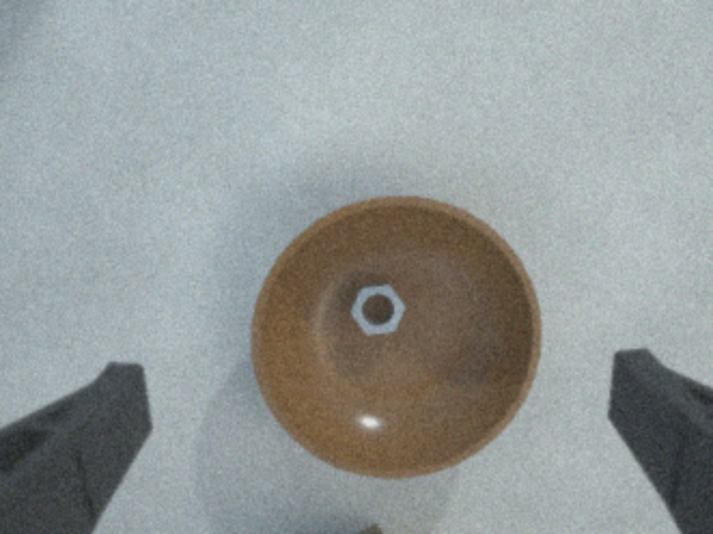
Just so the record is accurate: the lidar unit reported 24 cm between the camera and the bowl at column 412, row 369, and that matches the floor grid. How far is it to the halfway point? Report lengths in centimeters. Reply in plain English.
That comes to 12 cm.
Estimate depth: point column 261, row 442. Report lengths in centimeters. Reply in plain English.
That's 24.5 cm.
